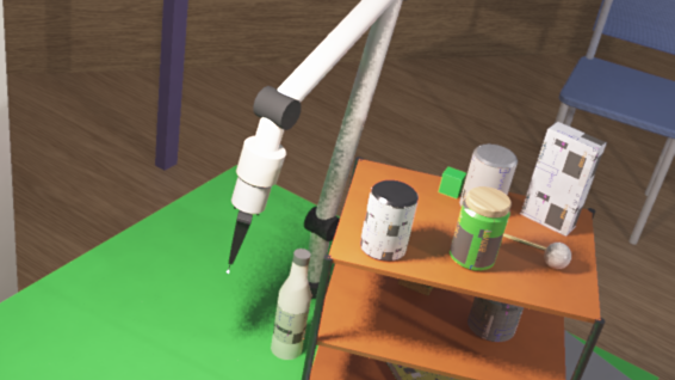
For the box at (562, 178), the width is 0.09 meters.
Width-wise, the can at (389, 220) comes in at 0.07 meters.
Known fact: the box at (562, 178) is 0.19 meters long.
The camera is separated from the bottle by 1.92 meters.
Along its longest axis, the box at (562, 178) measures 0.19 meters.
